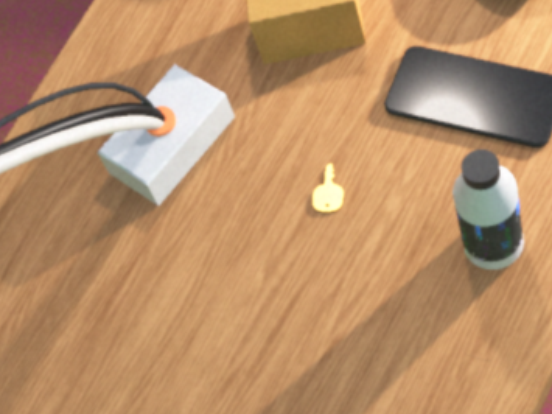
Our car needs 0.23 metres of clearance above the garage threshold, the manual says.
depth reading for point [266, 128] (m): 1.5
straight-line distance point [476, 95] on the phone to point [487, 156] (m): 0.2
